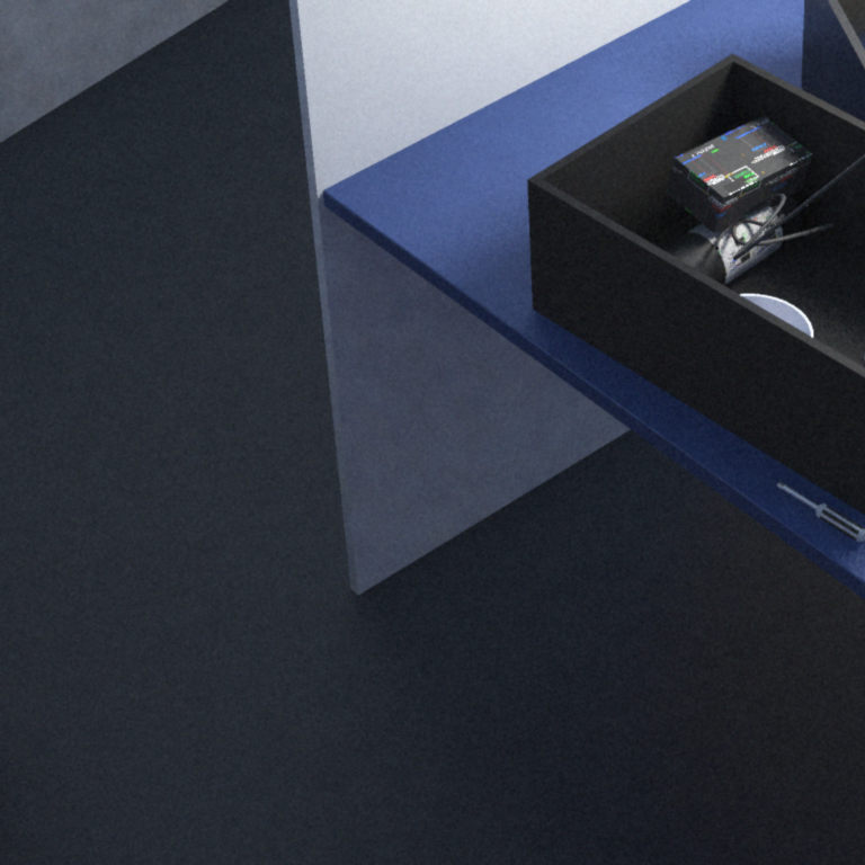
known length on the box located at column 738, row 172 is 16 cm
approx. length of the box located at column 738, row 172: 16 cm
